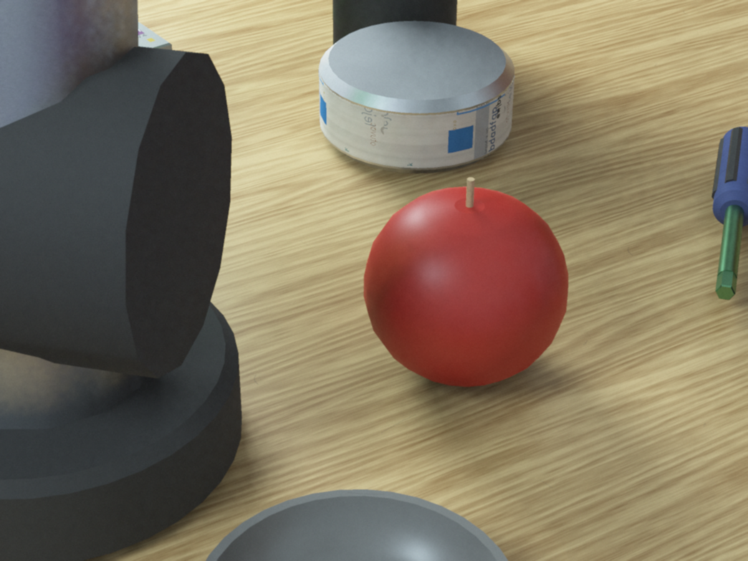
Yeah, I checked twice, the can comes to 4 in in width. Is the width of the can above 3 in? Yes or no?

Yes.

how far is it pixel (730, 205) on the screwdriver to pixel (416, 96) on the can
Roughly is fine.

7 in.

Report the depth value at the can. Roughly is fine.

31 in.

